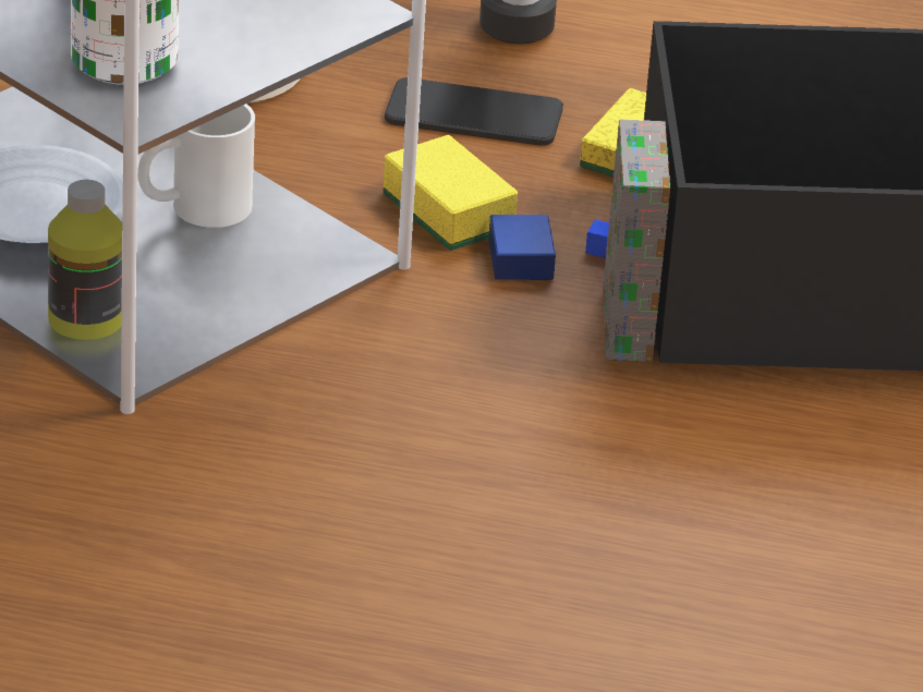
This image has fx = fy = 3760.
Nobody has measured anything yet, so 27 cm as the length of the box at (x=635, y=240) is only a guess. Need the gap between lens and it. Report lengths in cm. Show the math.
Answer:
Real span: about 19.5 cm
Edge pixels: (625, 359), (647, 121)
Apparent span = sqrt((647 - 625)^2 + (359 - 121)^2) = 239 px
Depth = focal length * real span / apparent span = 3760 * 19.5 / 239 = 306.8 cm
